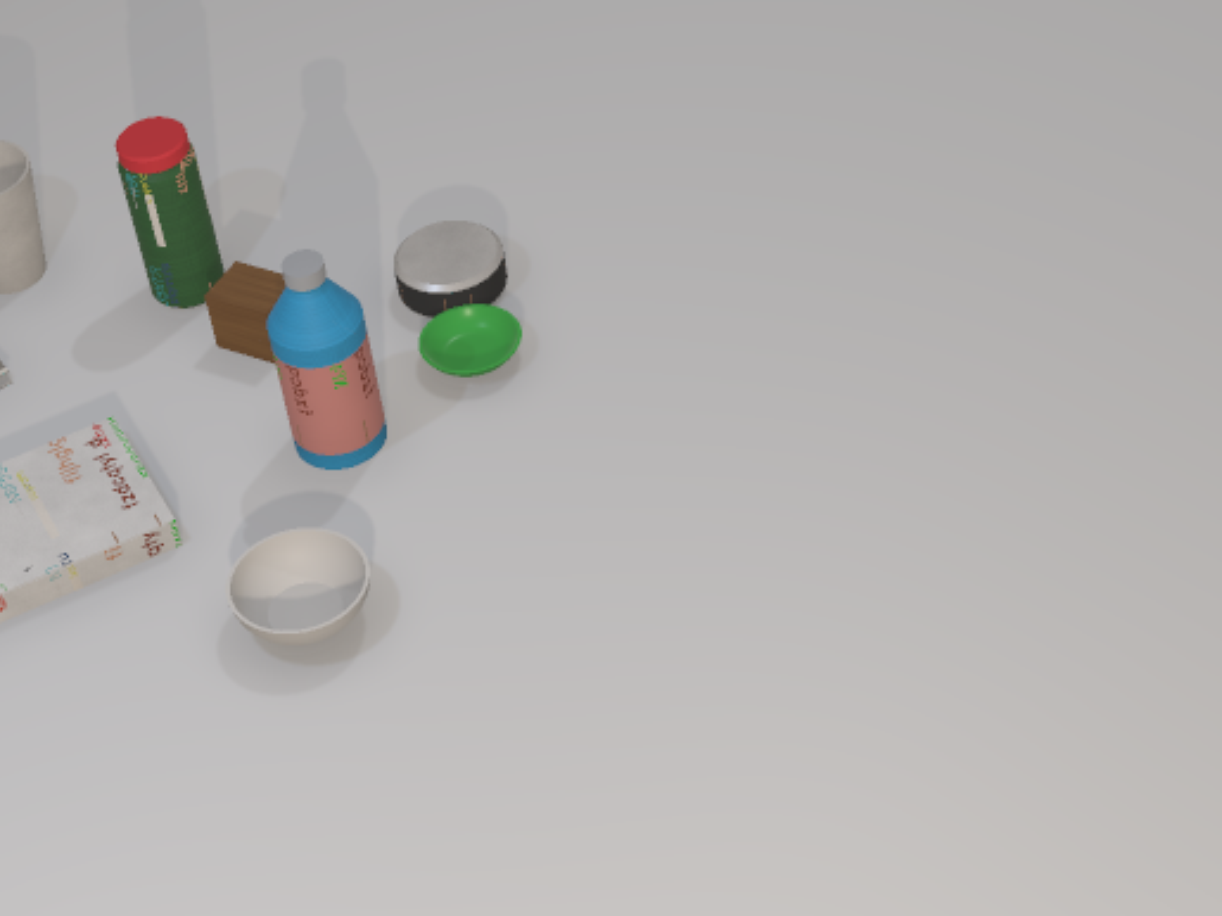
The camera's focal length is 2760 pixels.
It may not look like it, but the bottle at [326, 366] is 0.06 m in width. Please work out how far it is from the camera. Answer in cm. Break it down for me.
Physical size ~ 6.0 cm (given)
Edge pixels: (278, 369), (369, 349)
Size in pixels = sqrt((369 - 278)**2 + (369 - 349)**2) = 93 px
Distance = focal length * physical size / size in pixels = 2760 * 6.0 / 93 = 178.1 cm
